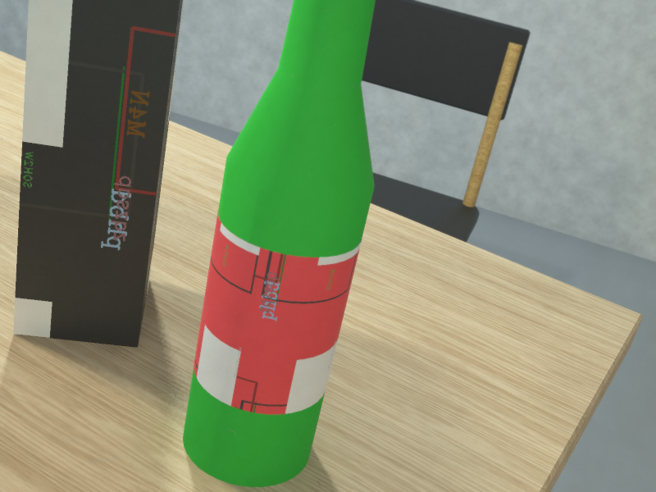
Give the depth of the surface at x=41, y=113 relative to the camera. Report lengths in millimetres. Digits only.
387
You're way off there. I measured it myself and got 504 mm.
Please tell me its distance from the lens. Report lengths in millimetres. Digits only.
504
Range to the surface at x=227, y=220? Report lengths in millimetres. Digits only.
432
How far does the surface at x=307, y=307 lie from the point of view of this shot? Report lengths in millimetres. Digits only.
437
